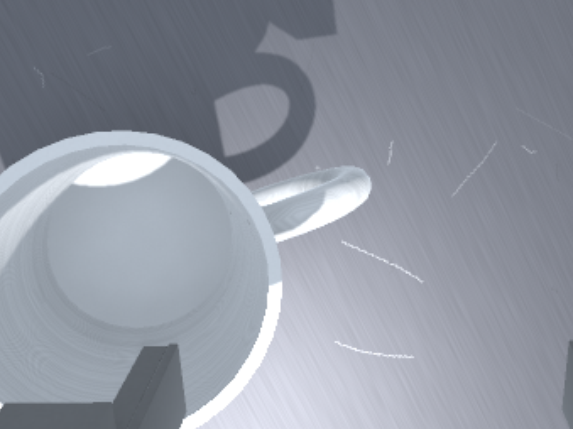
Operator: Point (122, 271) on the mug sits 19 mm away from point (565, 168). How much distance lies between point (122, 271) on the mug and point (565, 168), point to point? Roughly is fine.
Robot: It looks closer to 19 centimetres, so I'd double-check that 19 mm.
